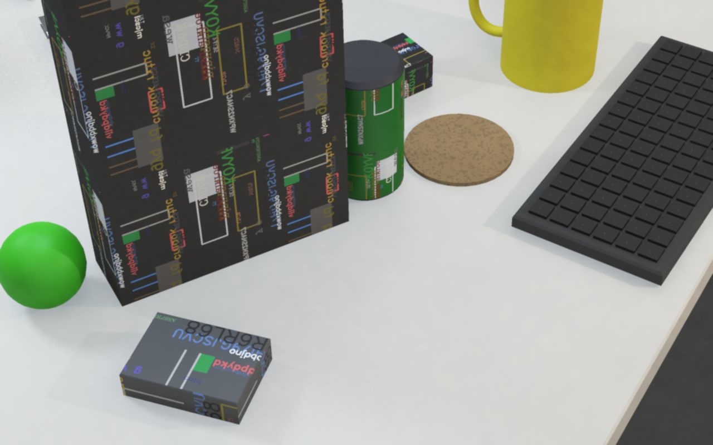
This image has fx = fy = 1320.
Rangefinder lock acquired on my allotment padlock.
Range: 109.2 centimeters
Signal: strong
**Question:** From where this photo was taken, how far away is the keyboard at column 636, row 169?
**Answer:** roughly 110 centimeters

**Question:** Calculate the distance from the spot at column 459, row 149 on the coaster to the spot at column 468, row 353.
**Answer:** roughly 23.2 centimeters

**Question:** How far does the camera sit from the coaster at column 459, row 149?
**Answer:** roughly 114 centimeters

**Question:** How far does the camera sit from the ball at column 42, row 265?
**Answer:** roughly 96.8 centimeters

